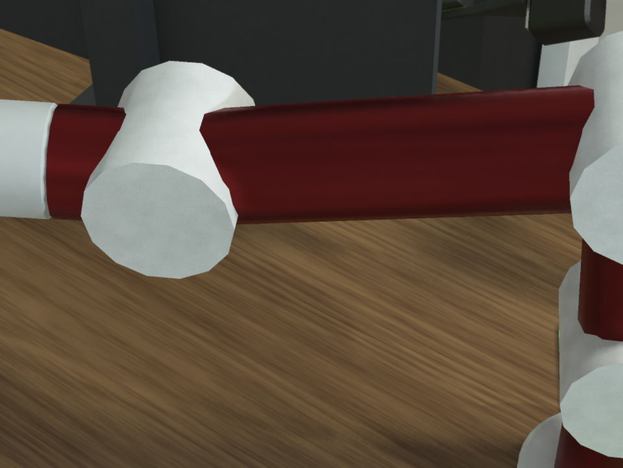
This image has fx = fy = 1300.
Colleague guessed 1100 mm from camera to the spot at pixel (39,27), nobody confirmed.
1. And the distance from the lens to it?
Depth: 1141 mm.
